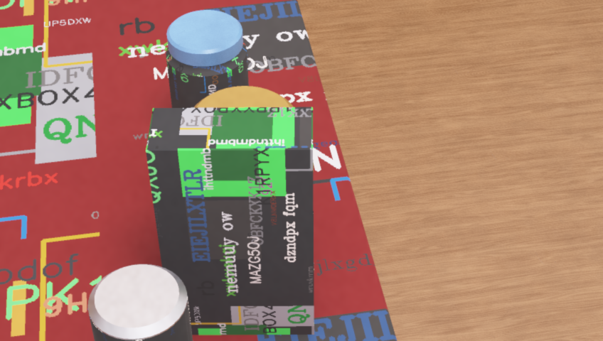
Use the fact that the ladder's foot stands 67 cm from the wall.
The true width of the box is 9.5 cm.
